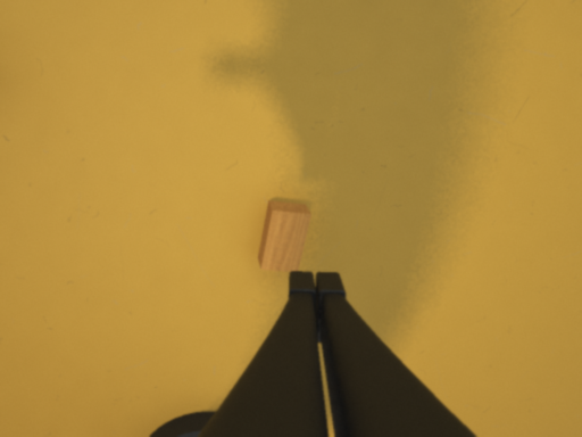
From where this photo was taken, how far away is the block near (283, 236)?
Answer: 26.6 cm
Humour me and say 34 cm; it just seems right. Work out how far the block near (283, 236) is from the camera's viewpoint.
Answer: 26.6 cm
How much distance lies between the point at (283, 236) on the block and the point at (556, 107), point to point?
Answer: 19.5 cm
